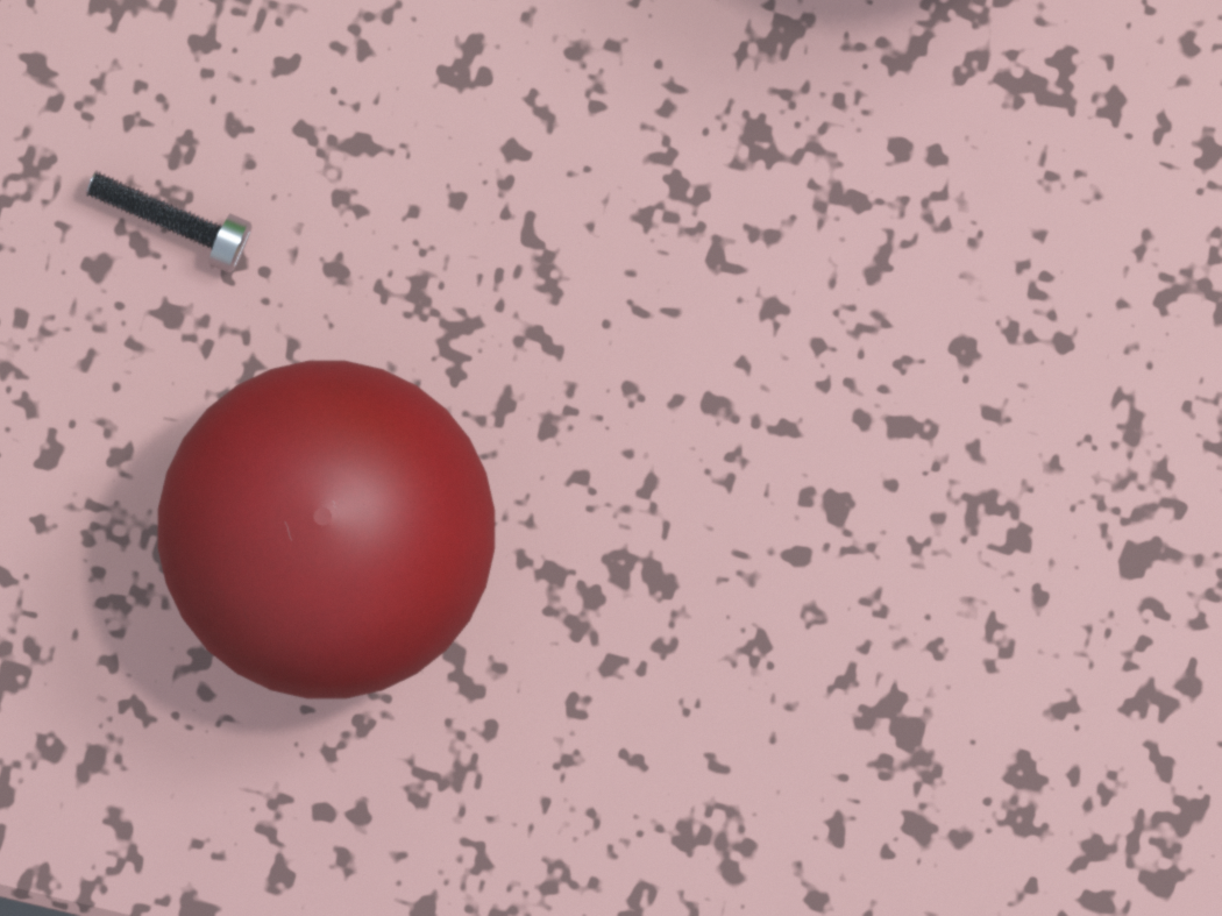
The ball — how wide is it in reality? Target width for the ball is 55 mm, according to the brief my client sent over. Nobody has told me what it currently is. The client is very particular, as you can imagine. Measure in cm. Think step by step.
Distance ~ 106.1 cm
Edge pixels: (157, 530), (494, 530)
Size in the image = 494 - 157 = 337 px
Focal length ~ 6410 px
True size = distance * size in the image / focal length = 106.1 * 337 / 6410 = 5.6 cm
